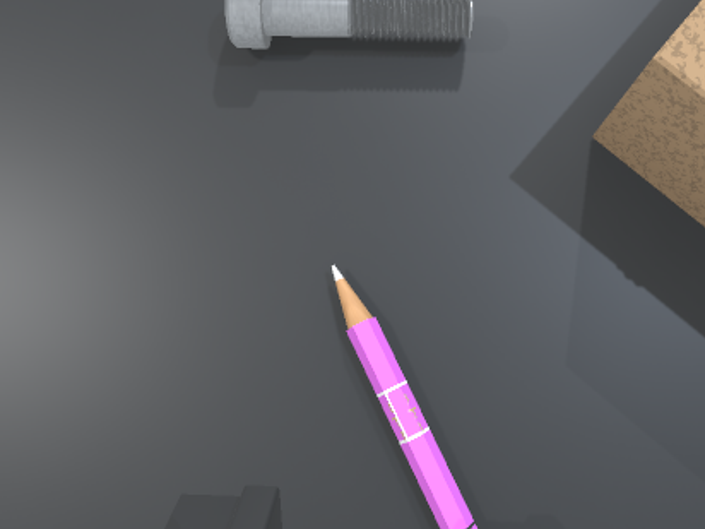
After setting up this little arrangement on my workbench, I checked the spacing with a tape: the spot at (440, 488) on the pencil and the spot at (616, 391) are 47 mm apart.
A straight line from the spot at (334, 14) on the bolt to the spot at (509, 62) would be 45 mm long.
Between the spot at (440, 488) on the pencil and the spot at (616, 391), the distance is 47 mm.
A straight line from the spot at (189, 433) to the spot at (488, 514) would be 70 mm long.
